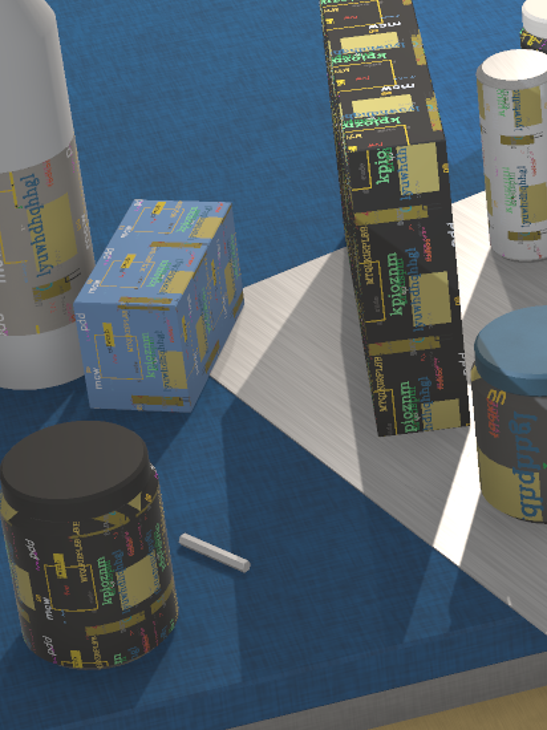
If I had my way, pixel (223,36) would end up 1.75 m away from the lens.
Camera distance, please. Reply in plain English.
It's roughly 2.31 m from the lens.

